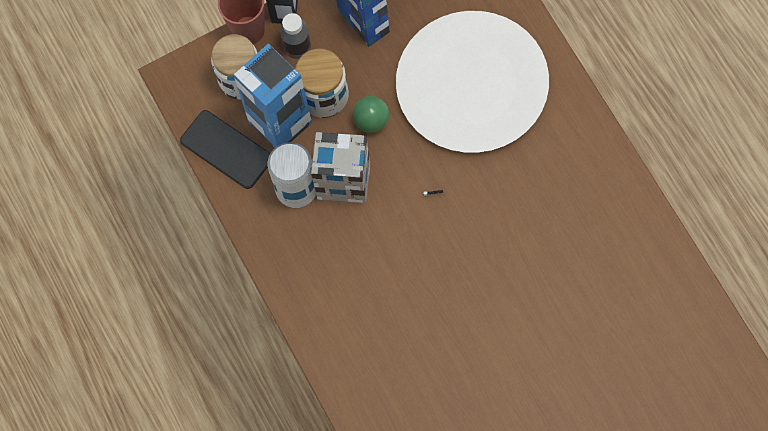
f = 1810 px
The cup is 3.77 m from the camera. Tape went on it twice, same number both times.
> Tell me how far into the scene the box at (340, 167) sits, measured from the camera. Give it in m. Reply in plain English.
The z-distance from the camera to the box at (340, 167) is 3.5 m.
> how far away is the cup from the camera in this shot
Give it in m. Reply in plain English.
The cup is at a depth of 3.77 m.
